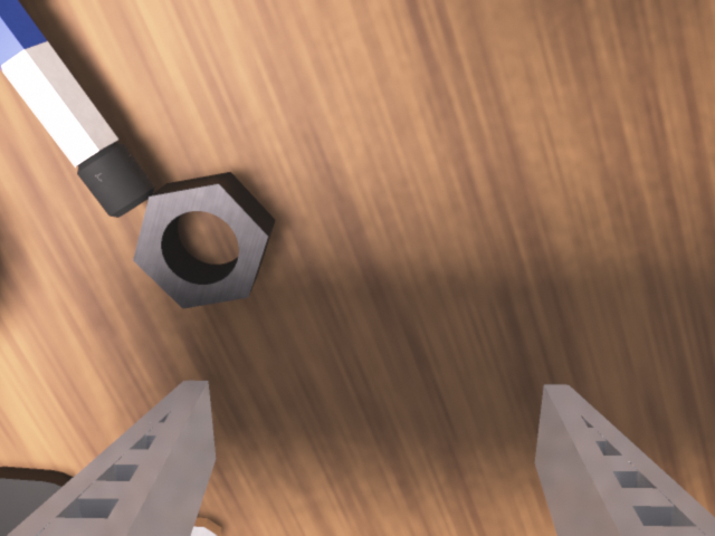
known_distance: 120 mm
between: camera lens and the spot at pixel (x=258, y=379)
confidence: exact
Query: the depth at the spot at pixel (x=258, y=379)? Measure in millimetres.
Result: 120mm
